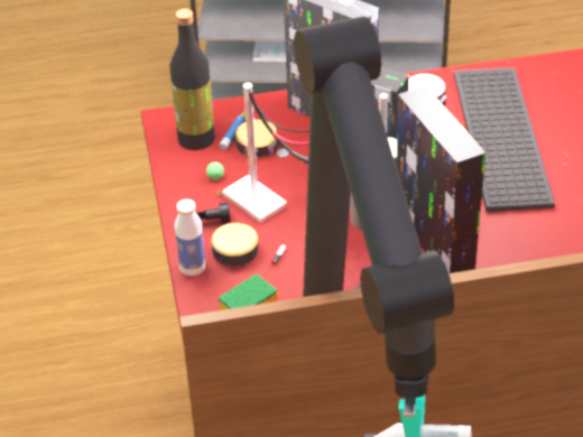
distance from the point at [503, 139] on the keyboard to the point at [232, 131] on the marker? 54 cm
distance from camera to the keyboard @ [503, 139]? 270 cm
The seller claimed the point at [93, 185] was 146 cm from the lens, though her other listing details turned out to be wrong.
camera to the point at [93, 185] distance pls 397 cm
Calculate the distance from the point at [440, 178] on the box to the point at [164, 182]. 60 cm
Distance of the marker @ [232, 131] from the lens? 274 cm
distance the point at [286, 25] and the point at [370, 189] 107 cm
